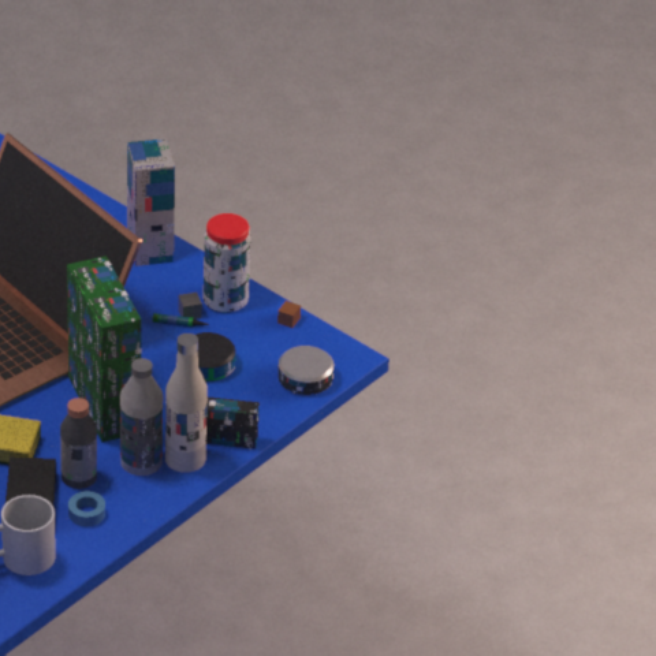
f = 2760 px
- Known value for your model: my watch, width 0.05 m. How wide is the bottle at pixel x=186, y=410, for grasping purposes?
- 0.06 m
